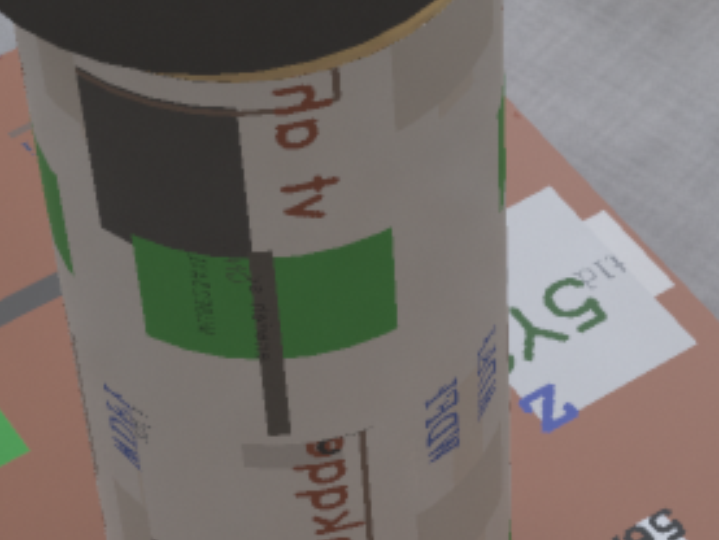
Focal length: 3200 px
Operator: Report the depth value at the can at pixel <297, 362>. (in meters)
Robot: Roughly 0.354 m
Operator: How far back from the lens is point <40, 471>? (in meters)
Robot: Roughly 0.45 m
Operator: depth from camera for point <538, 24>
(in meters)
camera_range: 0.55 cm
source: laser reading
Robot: Roughly 0.547 m. The 0.55 cm figure must have the wrong number or unit.
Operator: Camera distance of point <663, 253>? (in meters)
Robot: Roughly 0.513 m
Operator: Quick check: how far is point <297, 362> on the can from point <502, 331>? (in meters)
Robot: Roughly 0.037 m
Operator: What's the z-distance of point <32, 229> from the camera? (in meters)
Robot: Roughly 0.479 m
